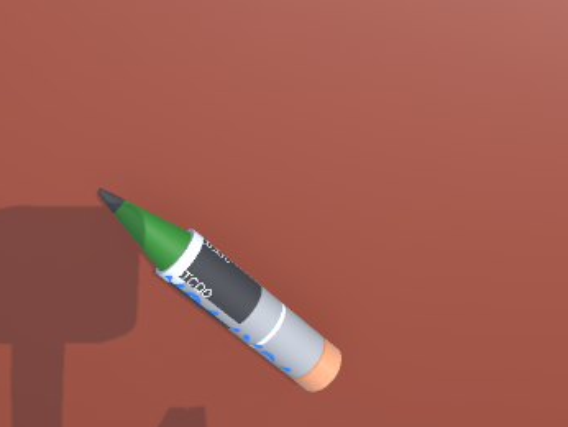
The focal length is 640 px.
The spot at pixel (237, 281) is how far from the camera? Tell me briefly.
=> 200 millimetres.
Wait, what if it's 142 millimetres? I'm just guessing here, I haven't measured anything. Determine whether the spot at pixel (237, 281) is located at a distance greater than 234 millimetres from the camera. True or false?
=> False.
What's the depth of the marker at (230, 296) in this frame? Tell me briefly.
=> Approximately 198 millimetres.
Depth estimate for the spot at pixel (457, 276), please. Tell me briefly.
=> Close to 224 millimetres.
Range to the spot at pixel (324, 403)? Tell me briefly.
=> 242 millimetres.
